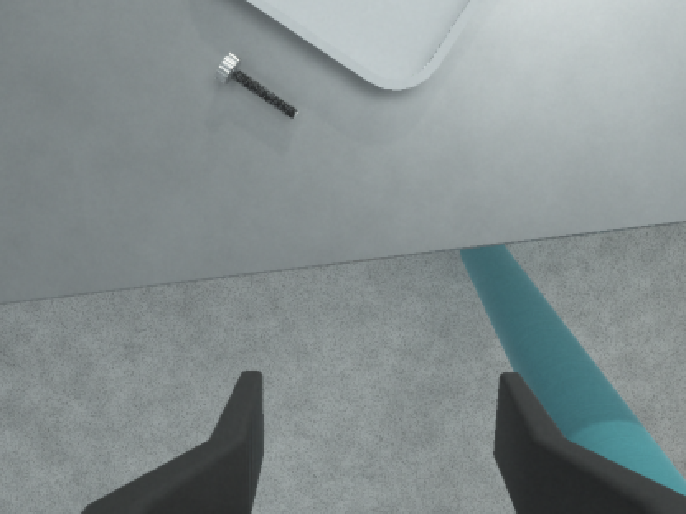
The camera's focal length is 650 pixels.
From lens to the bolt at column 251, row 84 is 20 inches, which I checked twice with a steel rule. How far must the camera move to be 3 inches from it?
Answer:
17 inches.
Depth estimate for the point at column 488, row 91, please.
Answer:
20.2 inches.
